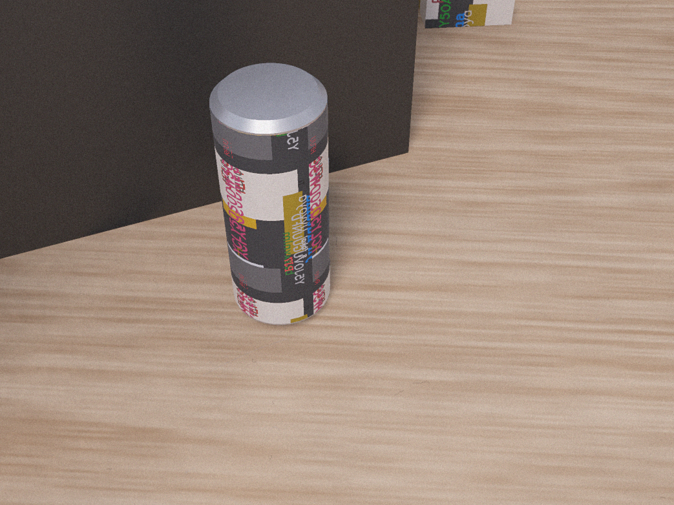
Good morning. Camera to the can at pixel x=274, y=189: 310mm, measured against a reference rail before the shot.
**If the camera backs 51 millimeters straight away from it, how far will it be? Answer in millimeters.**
361 millimeters.

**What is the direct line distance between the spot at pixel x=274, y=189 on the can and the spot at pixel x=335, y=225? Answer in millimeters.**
104 millimeters.

